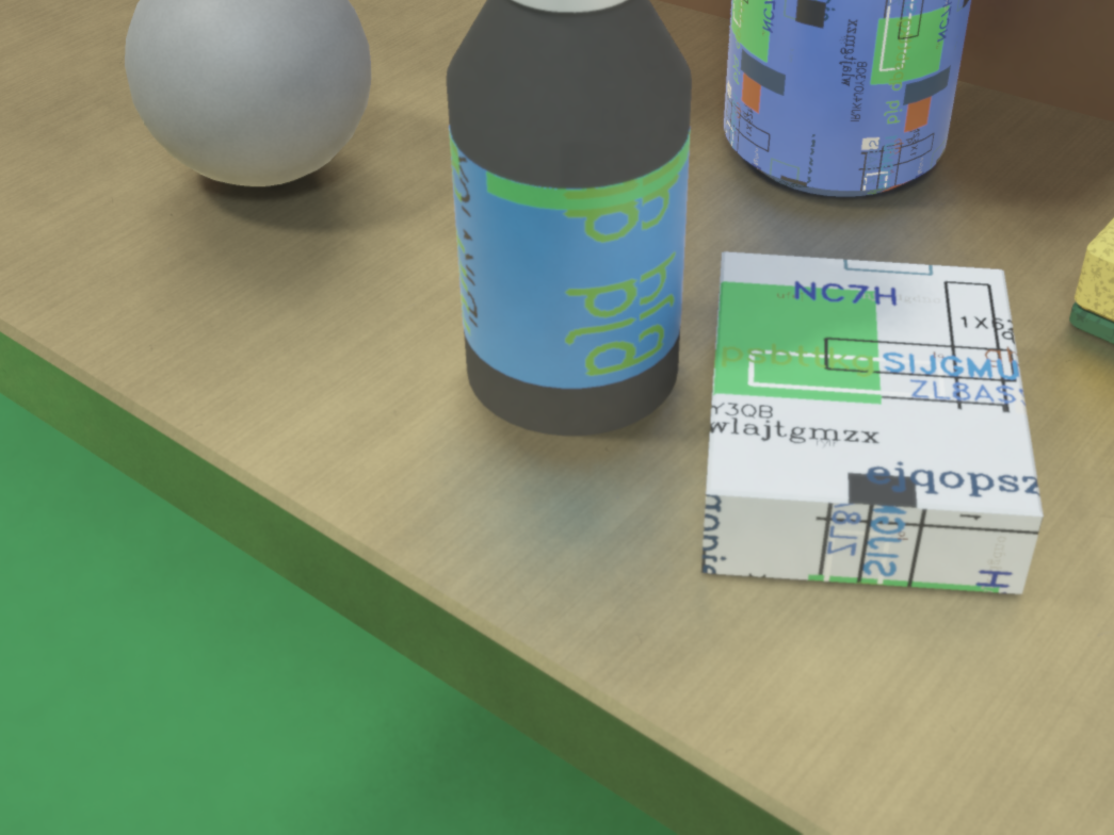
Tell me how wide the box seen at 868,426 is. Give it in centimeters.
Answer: Roughly 6.9 cm
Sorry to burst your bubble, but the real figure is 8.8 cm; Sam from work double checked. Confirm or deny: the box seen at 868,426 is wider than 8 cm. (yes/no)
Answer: Yes
